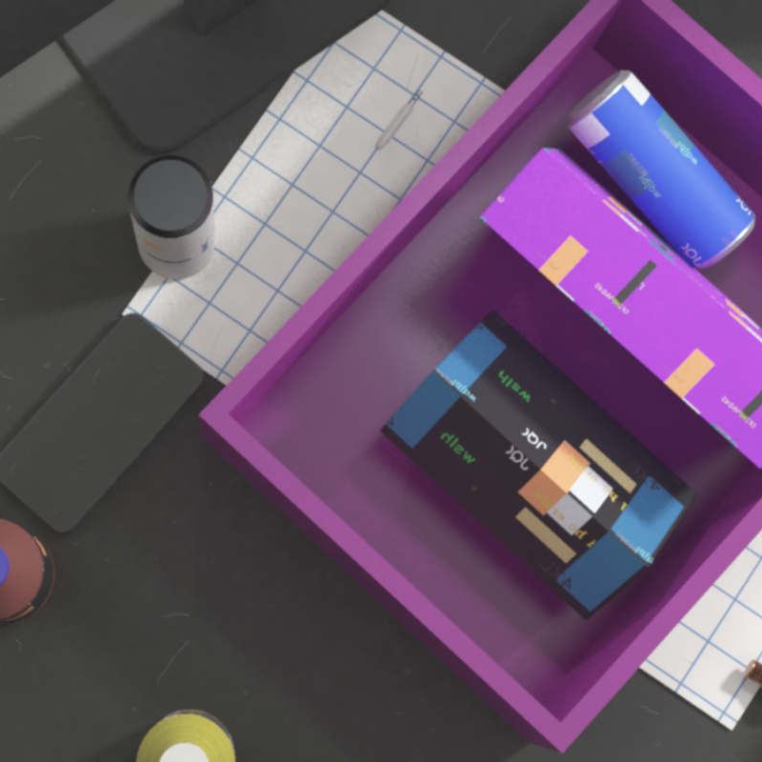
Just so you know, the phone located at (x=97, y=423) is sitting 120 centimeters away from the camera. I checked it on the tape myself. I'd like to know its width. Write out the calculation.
Distance = 120.0 cm (your figure)
Edges: (58, 388), (136, 458)
Span in pixels = √((136 − 58)² + (458 − 388)²) = 105 px
Focal length ≈ 1840 px
Physical span = distance × span in pixels / focal length = 120.0 × 105 / 1840 = 6.8 cm
